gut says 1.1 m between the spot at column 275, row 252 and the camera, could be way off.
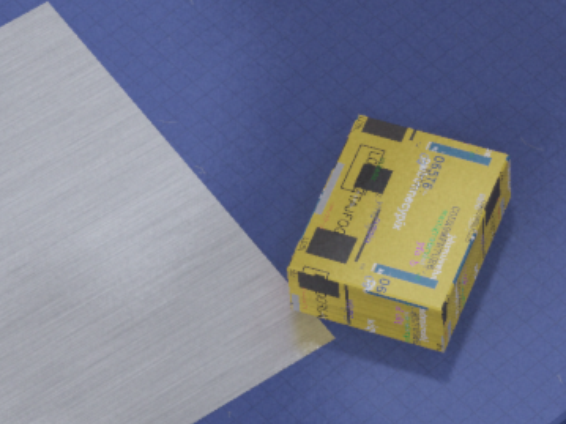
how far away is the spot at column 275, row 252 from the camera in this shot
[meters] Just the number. 1.52
